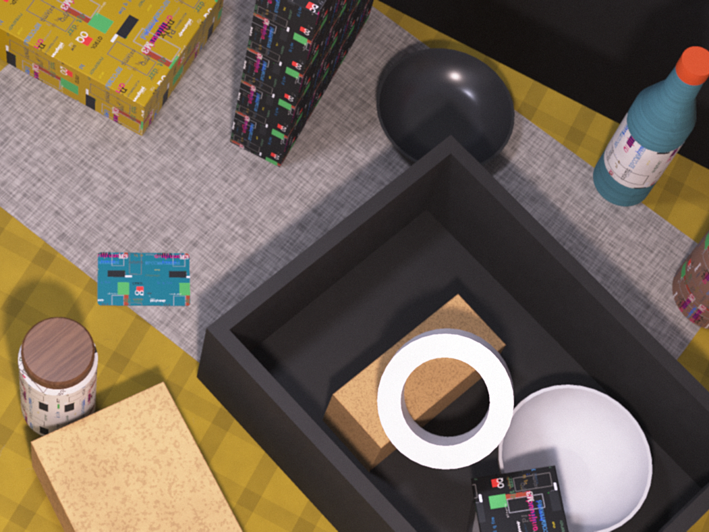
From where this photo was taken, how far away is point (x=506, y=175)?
Maybe 1.72 m.

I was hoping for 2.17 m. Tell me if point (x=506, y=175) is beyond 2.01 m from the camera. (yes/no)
no

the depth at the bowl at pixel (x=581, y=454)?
Roughly 1.6 m from the viewpoint.

